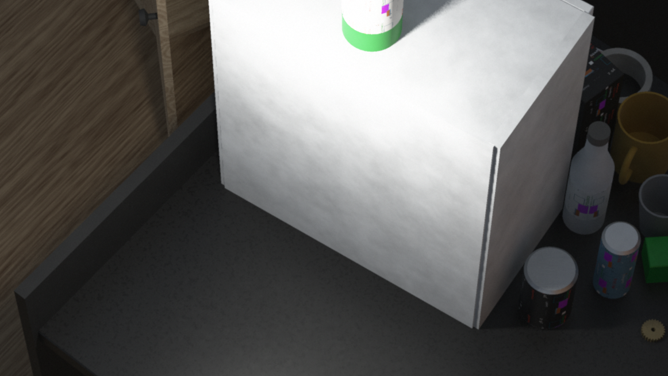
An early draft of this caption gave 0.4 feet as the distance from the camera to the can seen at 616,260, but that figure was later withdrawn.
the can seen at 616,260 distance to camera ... 10.9 feet
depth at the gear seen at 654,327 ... 11.2 feet
